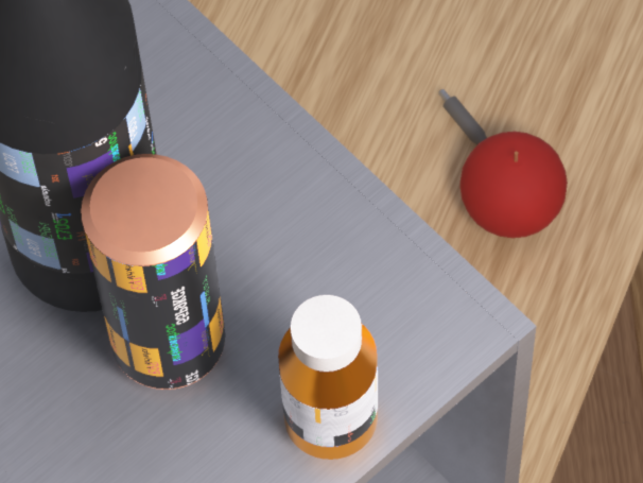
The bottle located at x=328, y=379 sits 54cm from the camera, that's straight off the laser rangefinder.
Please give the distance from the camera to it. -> 54cm
